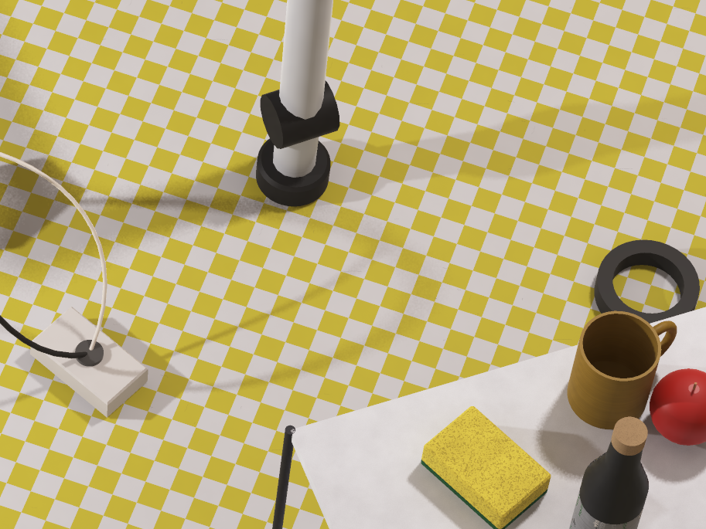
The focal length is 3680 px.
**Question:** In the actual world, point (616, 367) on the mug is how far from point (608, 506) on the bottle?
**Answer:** About 0.9 feet

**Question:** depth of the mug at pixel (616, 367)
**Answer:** About 11.7 feet

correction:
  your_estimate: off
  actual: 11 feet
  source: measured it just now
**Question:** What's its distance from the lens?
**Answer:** 11 feet

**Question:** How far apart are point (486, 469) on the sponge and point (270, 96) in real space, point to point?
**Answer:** About 1.8 feet

